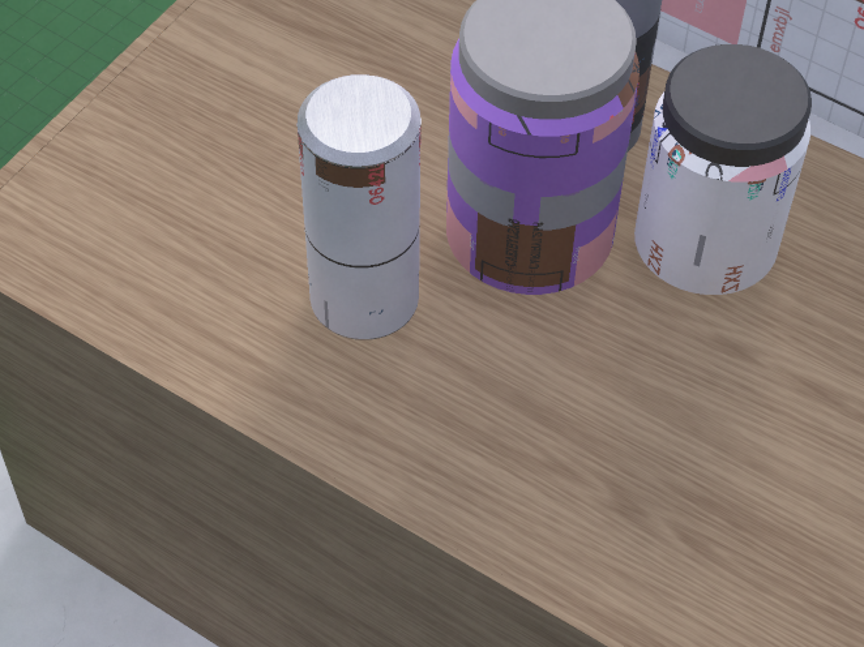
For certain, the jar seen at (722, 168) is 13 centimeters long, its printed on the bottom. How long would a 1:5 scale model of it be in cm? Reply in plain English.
Going by the figure you gave, it's 2.6 centimeters.

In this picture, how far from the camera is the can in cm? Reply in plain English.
Depth: 80.8 centimeters.

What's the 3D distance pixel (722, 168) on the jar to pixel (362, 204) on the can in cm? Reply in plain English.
Straight line: 17.4 centimeters.

